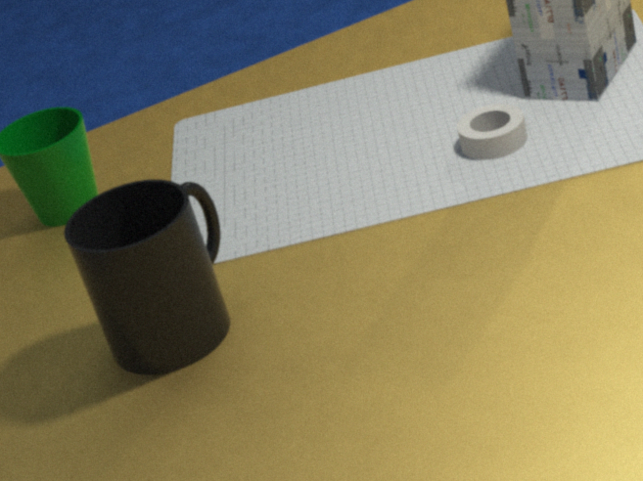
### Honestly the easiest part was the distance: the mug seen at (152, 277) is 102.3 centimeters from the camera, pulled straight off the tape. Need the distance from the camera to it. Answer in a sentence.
No need to estimate: it's 102.3 centimeters.

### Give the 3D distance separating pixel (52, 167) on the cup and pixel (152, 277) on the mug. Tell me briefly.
26.7 centimeters

